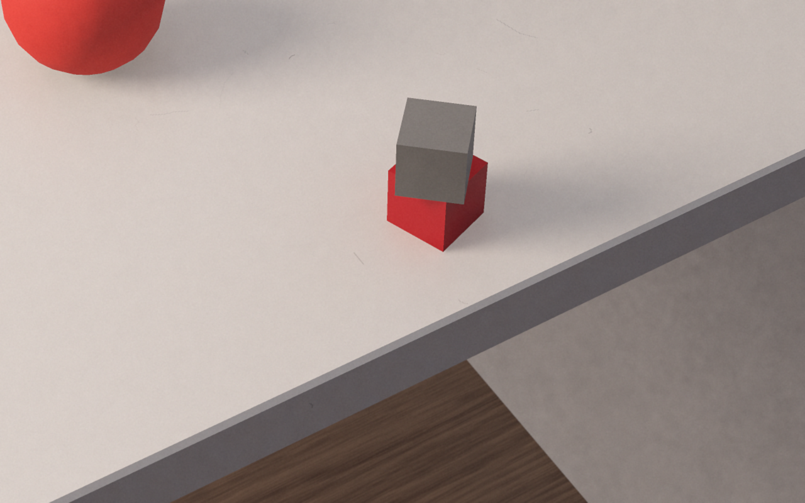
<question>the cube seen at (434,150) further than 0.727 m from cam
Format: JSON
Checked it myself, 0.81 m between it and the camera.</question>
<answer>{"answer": true}</answer>
